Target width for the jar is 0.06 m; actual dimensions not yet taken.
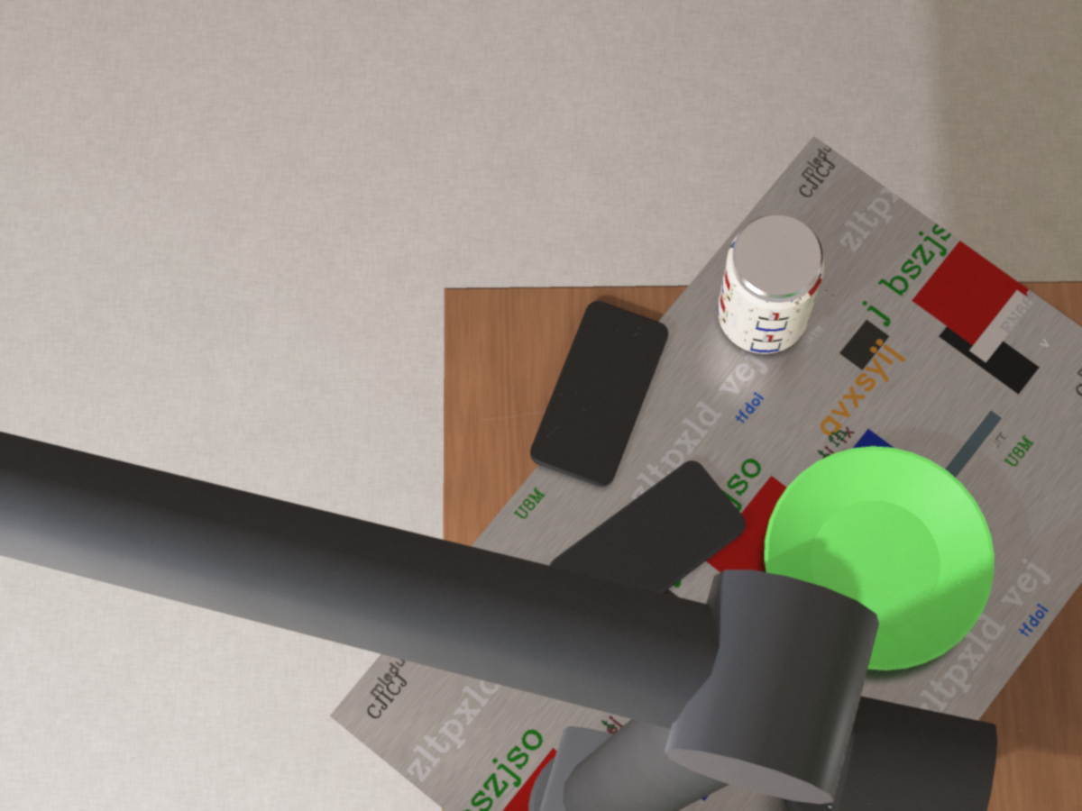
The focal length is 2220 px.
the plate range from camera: 1.81 m
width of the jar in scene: 0.08 m
